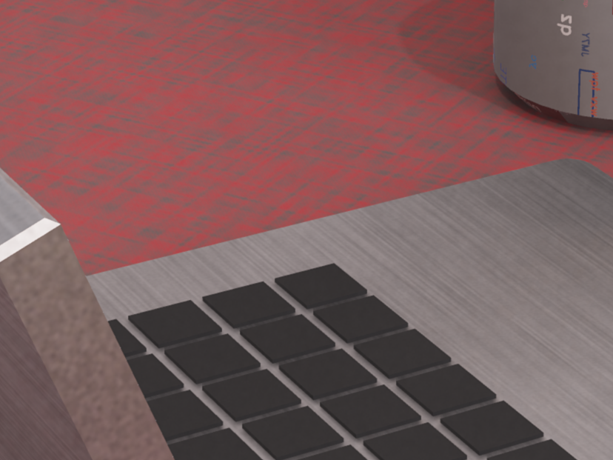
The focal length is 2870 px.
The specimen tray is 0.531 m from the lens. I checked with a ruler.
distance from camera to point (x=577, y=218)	0.703 m
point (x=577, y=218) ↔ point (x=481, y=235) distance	0.026 m
